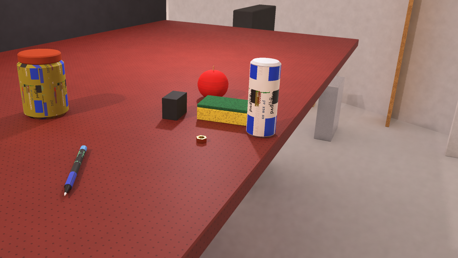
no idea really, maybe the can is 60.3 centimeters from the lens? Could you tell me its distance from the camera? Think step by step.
True span ≈ 5.1 cm
Opposite edges: (248, 97), (278, 98)
Span in the image = √((278 − 248)² + (98 − 97)²) = 30 px
Focal length ≈ 420 px
Distance from the camera = focal length × true span / span in the image = 420 × 5.1 / 30 = 71.4 cm
